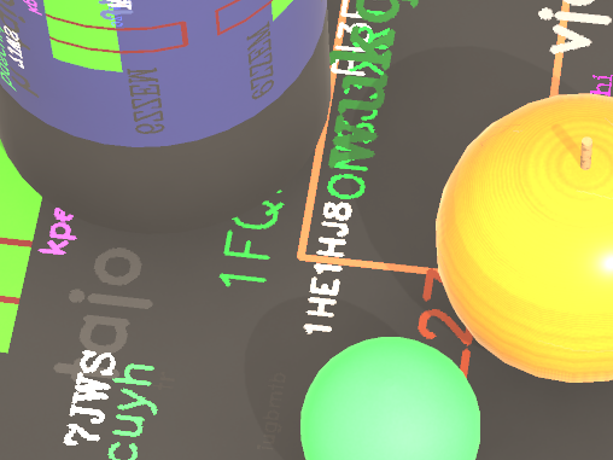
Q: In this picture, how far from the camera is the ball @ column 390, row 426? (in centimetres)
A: 77.3
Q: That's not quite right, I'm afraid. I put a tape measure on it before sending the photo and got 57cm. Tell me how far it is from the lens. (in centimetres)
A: 57
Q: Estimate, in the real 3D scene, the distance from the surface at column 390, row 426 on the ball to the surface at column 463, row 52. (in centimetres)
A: 10.3
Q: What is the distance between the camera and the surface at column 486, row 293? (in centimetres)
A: 57.9
